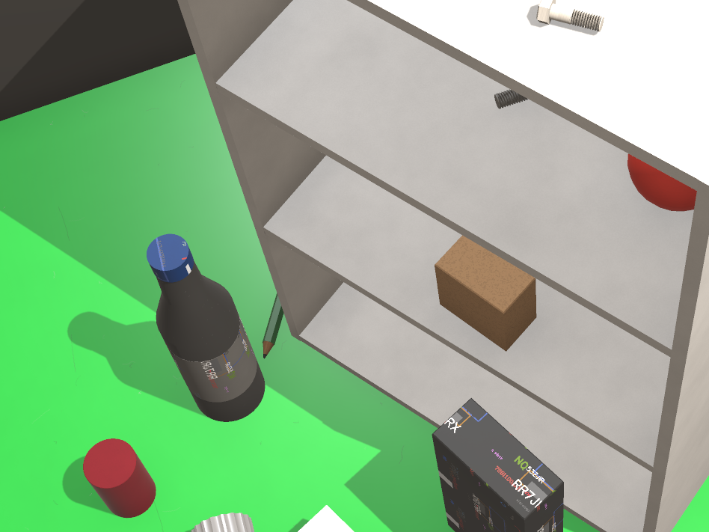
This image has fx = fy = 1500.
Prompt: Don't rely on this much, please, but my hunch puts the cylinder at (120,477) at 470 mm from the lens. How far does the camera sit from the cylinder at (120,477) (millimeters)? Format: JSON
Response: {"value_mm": 1158}

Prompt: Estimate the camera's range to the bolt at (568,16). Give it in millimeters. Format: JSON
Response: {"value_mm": 734}

